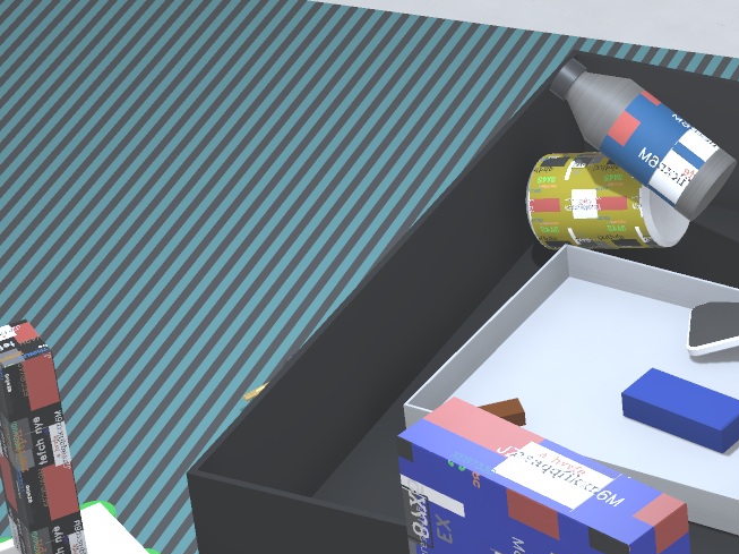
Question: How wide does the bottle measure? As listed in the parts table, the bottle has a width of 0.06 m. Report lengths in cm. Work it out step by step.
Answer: Real size = 6.0 cm, as given
So the width is 6.0 cm.
